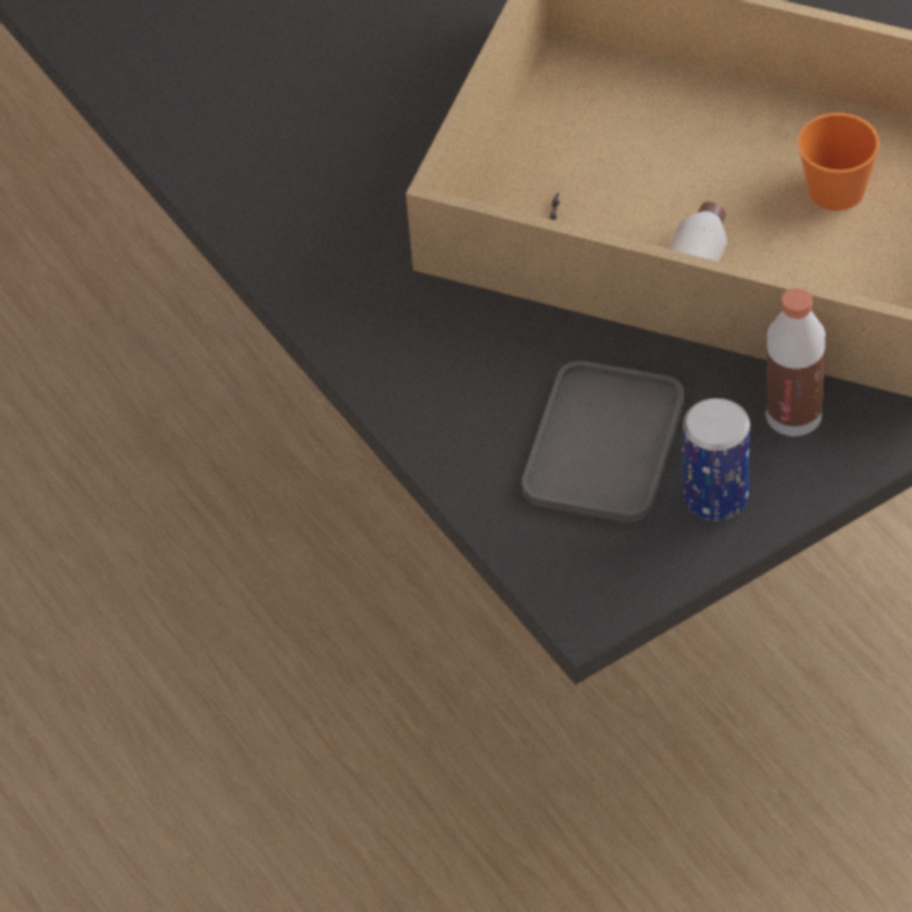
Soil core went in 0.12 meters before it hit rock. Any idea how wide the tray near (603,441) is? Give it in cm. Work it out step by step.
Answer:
Depth ≈ 376.9 cm
Endpoints: (542, 422), (666, 460)
Apparent size = √((666 − 542)² + (460 − 422)²) = 130 px
Focal length ≈ 3650 px
True size = depth × apparent size ÷ focal length = 376.9 × 130 ÷ 3650 = 13.4 cm
